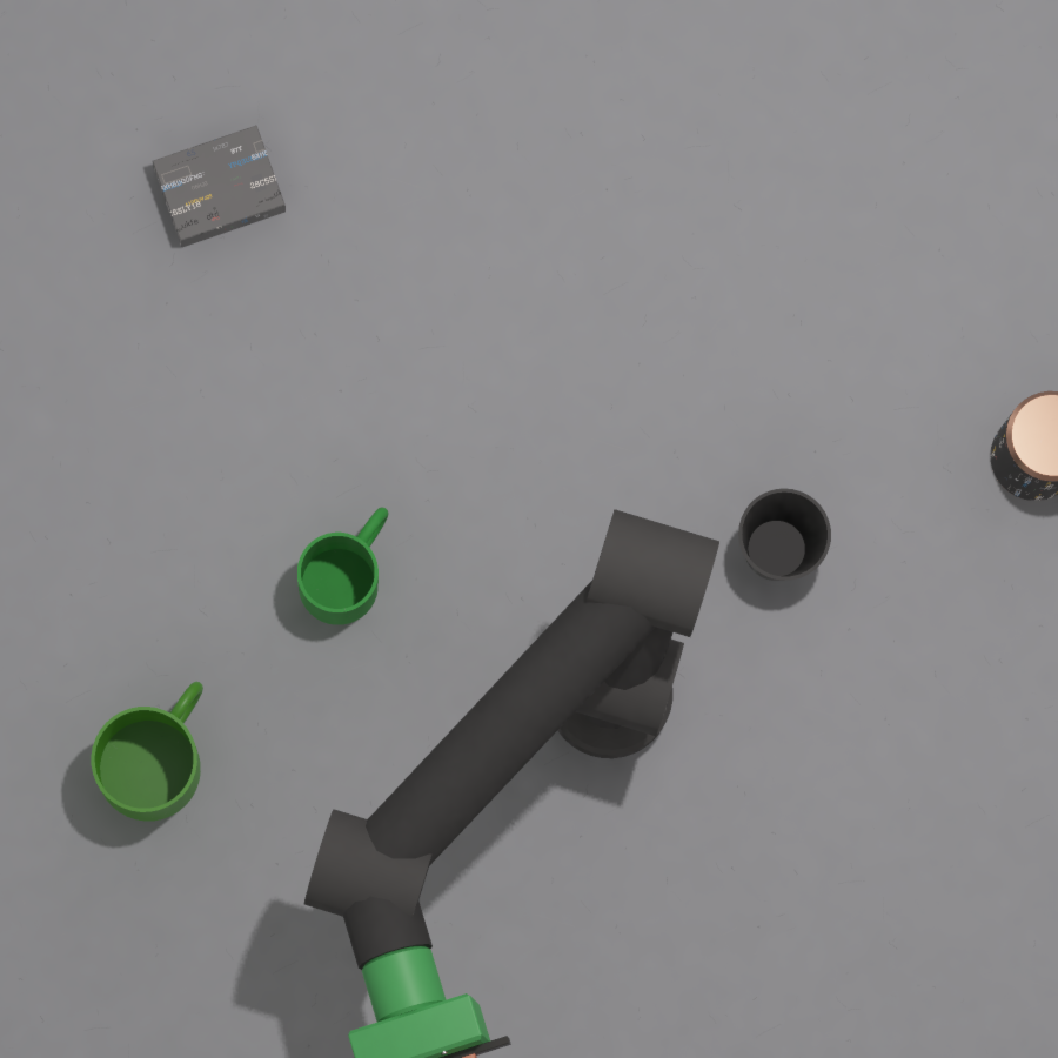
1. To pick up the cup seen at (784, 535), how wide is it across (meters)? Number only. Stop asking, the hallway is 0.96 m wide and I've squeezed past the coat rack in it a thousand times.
0.08
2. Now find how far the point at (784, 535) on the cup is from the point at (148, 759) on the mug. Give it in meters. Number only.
0.56
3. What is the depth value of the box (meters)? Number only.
3.98
